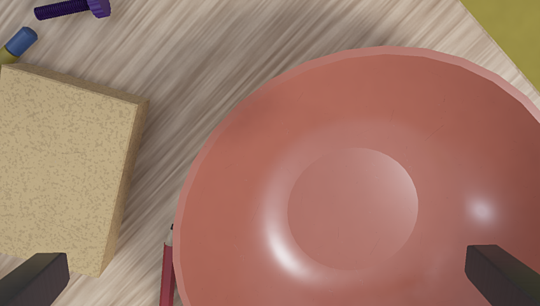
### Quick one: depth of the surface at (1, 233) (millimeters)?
Roughly 198 millimetres

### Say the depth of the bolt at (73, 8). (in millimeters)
Roughly 185 millimetres

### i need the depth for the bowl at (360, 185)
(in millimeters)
Roughly 212 millimetres

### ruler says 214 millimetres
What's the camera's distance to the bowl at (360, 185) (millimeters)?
214 millimetres

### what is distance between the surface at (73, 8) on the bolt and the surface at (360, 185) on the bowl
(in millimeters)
Roughly 161 millimetres

